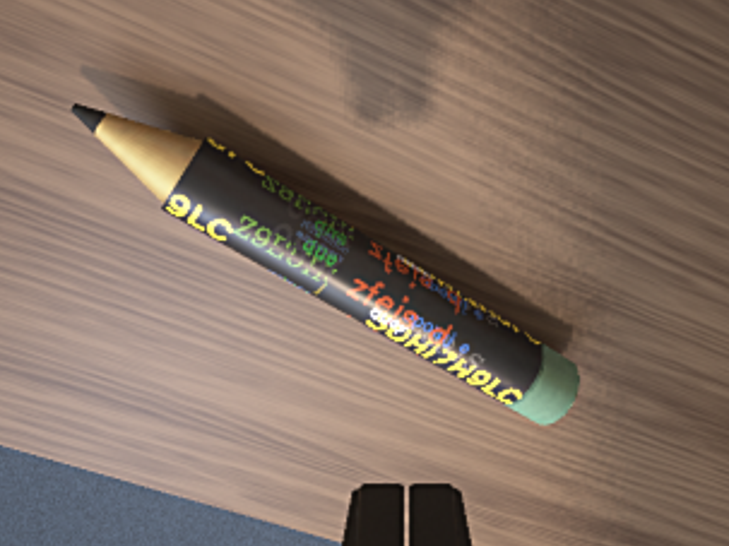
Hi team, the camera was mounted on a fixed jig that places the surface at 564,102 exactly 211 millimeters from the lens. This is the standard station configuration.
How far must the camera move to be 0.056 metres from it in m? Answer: 0.155 metres.
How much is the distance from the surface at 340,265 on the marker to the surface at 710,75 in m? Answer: About 0.127 metres.
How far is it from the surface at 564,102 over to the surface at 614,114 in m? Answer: About 0.017 metres.
